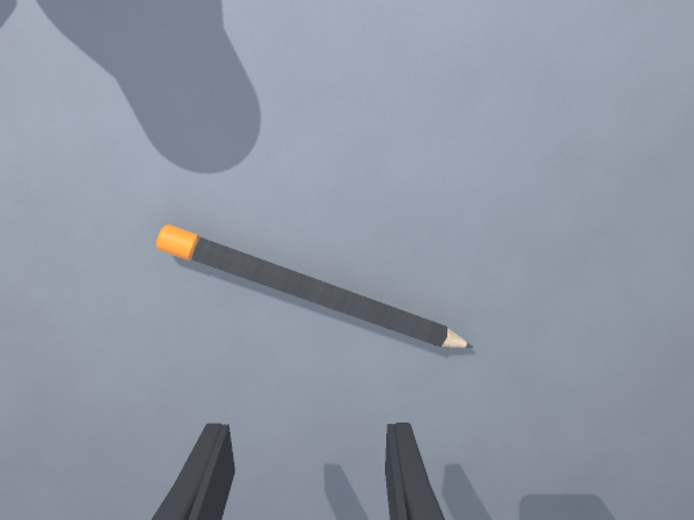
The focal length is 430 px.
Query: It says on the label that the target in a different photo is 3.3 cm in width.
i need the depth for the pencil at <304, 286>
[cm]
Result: Roughly 15.1 centimeters.
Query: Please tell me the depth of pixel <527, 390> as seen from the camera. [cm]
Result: 18.5 centimeters or so.
